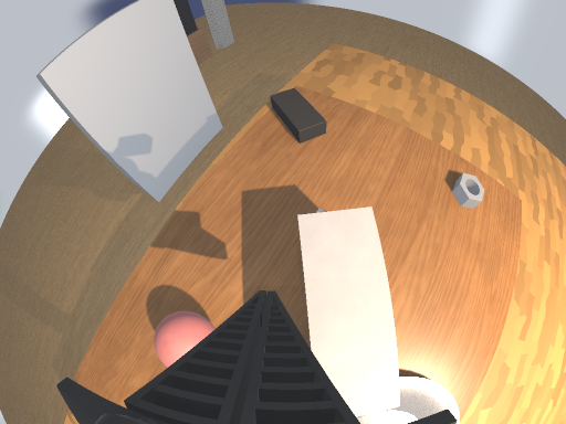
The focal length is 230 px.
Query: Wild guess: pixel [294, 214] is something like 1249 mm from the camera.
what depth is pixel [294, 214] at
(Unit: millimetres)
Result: 247
